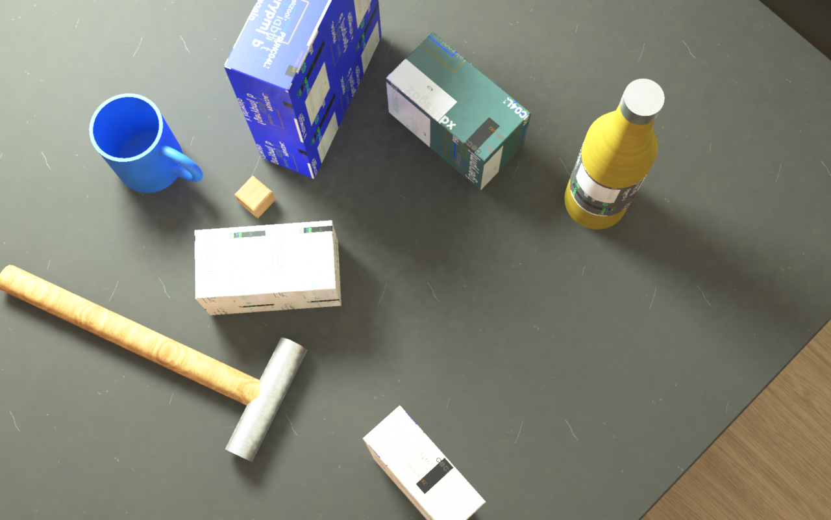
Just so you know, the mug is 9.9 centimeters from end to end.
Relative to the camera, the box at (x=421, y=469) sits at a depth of 75.9 centimeters.
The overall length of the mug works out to 9.9 centimeters.
